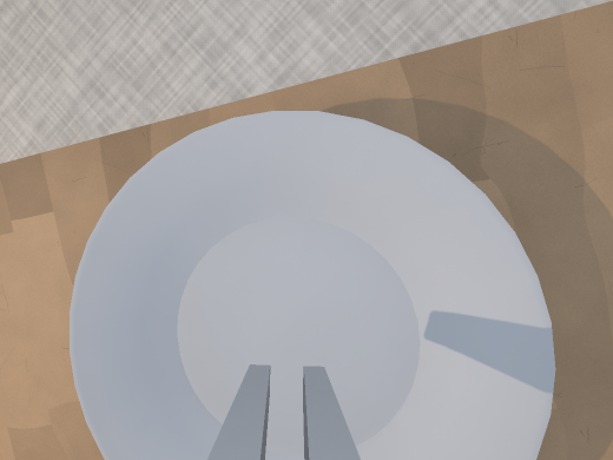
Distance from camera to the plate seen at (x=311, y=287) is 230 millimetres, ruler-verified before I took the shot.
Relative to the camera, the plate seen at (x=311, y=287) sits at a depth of 230 millimetres.
